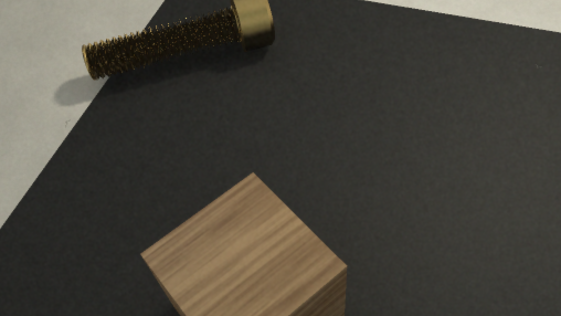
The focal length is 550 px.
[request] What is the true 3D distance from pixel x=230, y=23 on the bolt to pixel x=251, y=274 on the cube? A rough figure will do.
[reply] About 0.15 meters, straight-line.
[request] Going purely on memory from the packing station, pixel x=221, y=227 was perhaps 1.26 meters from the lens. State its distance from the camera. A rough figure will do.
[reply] About 0.19 meters from the camera.
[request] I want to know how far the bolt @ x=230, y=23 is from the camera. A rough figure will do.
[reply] Looks like 0.29 meters.
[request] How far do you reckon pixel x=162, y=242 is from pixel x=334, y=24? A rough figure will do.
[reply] approx 0.18 meters
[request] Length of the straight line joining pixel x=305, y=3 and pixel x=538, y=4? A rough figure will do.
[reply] approx 0.13 meters
